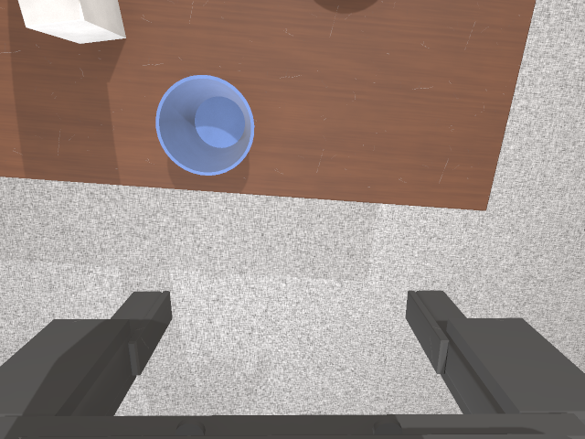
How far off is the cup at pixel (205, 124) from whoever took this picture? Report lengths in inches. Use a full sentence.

Along the camera's viewing axis, the cup at pixel (205, 124) is 16.9 in out.

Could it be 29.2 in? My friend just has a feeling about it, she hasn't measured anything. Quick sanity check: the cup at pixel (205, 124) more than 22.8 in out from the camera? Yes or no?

no

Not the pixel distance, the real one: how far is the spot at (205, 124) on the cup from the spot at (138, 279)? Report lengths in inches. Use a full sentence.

A straight line from the spot at (205, 124) on the cup to the spot at (138, 279) would be 46.8 in long.

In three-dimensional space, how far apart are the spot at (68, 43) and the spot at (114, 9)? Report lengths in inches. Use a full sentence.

The 3D distance between the spot at (68, 43) and the spot at (114, 9) comes to 2.7 in.

